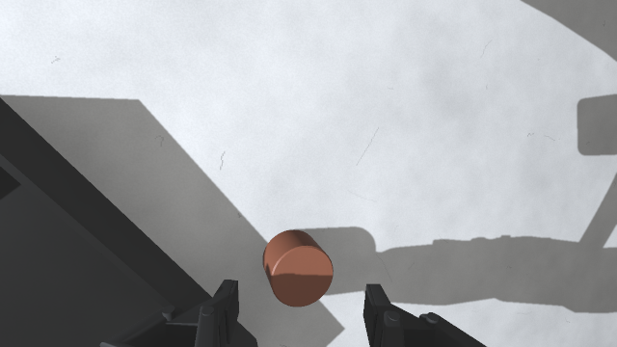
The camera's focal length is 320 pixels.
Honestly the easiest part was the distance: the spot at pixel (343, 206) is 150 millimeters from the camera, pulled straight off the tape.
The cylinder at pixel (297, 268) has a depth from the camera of 125 millimeters.
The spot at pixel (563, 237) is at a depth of 200 millimeters.
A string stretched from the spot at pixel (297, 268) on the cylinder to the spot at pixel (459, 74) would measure 121 millimeters.
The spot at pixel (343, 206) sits 150 millimeters from the camera.
